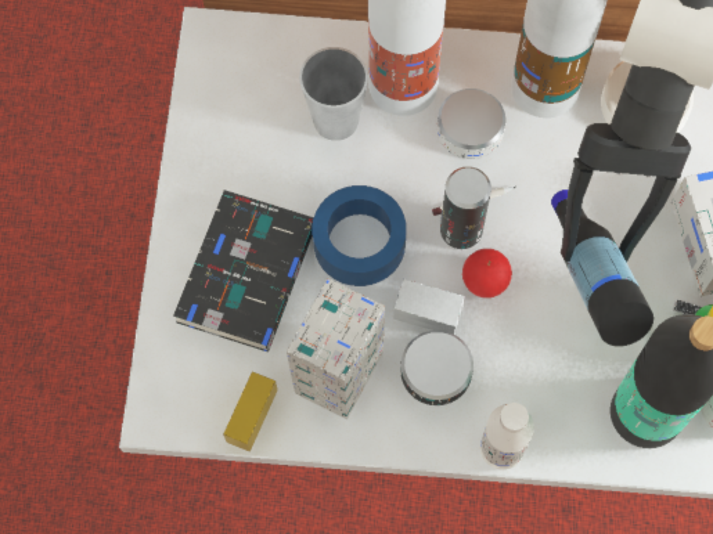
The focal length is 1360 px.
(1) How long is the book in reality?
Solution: 0.17 meters
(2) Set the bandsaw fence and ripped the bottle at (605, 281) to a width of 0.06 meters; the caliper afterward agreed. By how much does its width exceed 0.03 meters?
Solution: 0.03 meters
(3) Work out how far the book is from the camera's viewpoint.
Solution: 1.71 meters
